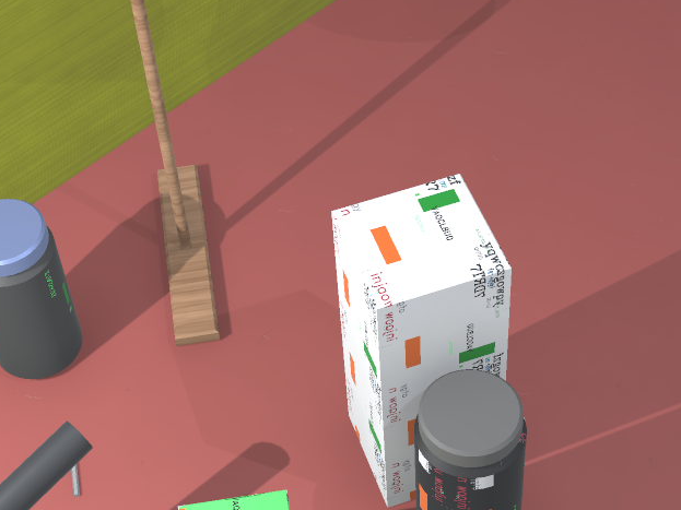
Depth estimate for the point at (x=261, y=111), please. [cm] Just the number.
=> 121.8
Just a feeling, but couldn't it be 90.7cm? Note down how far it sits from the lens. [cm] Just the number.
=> 121.8
